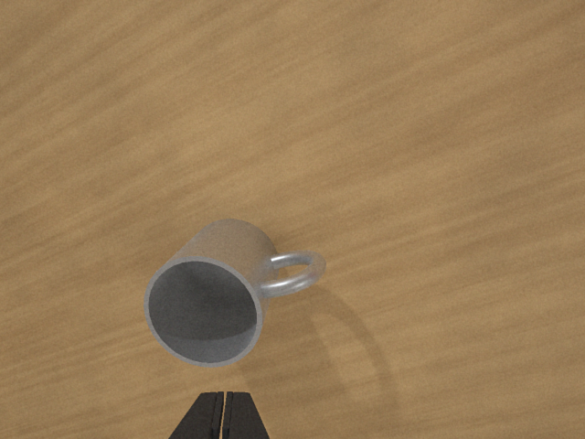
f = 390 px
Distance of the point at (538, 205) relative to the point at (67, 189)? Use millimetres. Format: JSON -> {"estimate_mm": 329}
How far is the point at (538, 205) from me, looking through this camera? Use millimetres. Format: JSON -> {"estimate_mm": 258}
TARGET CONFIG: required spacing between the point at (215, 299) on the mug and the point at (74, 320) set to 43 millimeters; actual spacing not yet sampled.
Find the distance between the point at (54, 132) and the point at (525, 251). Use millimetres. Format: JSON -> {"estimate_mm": 339}
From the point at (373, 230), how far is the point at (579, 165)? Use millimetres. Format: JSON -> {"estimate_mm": 126}
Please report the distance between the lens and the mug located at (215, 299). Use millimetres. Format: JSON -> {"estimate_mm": 292}
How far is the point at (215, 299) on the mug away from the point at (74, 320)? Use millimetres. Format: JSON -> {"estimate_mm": 132}
